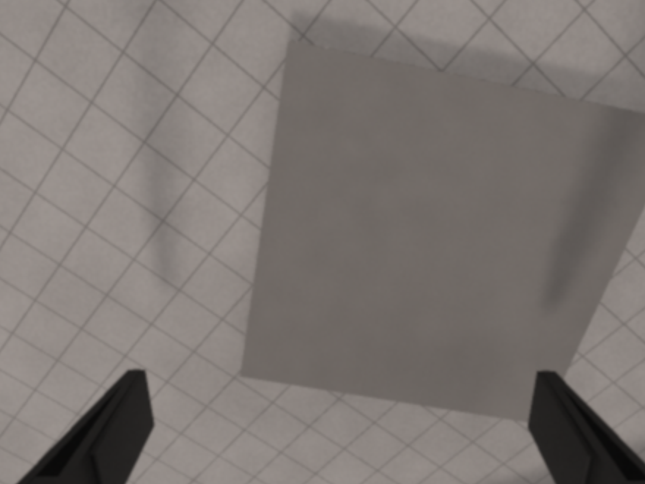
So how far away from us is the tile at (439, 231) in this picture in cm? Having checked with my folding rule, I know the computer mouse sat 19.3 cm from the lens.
About 9.9 cm.
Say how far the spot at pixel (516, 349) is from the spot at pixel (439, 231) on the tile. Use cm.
About 3.4 cm.
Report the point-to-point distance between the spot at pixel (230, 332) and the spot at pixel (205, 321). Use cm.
About 0.6 cm.
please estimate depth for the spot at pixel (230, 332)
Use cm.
About 11.3 cm.
